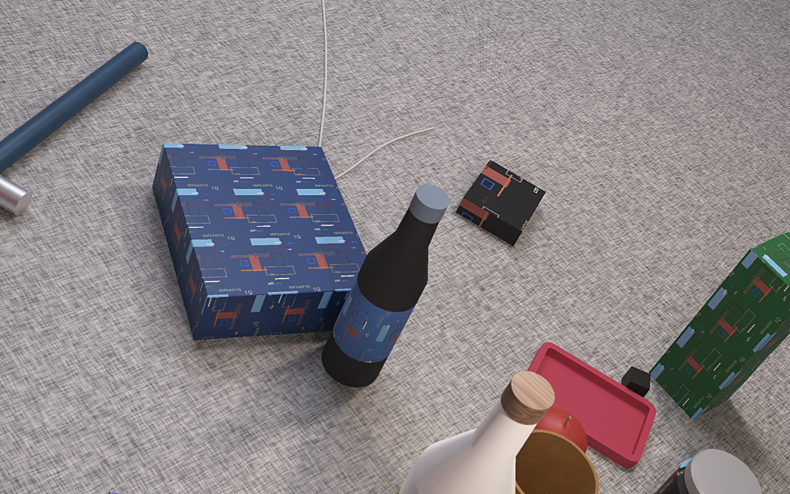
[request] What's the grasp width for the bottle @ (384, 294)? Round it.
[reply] 0.06 m
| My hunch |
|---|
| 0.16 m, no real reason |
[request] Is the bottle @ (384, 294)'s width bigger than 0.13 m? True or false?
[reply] false
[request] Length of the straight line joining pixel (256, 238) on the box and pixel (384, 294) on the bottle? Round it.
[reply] 0.16 m
